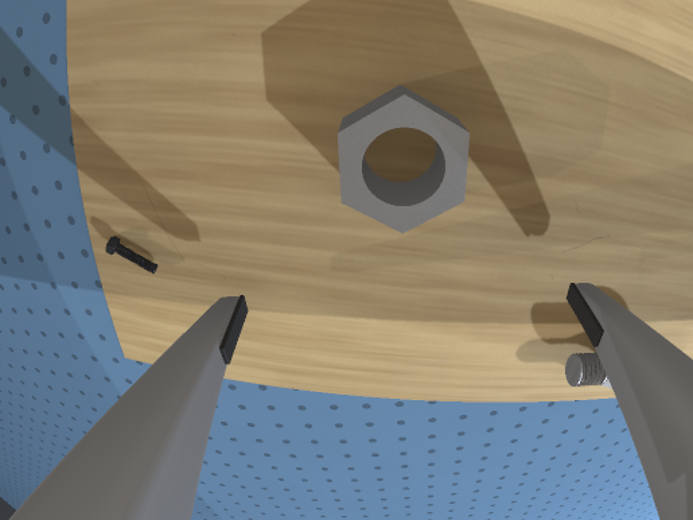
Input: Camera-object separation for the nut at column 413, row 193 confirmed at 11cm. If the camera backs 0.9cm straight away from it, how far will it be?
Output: 11.9cm
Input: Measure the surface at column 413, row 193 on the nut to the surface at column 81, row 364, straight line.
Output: About 18.6cm
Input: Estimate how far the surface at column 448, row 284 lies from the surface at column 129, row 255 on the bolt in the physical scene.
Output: About 11.3cm
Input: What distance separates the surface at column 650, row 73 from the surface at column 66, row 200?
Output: About 20.4cm
